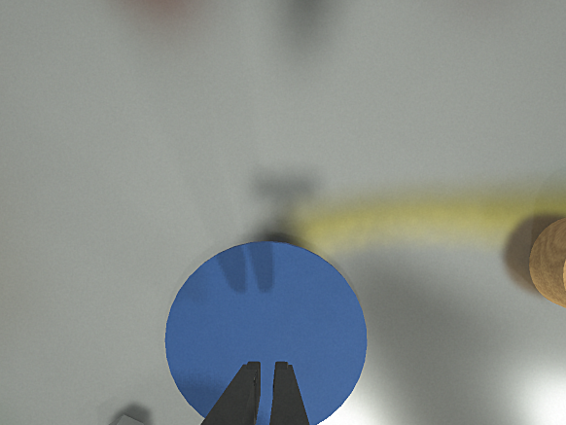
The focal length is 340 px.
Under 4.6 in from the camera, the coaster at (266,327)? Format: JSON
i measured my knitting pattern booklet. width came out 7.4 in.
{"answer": false}
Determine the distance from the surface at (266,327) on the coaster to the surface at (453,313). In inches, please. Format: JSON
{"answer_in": 3.8}
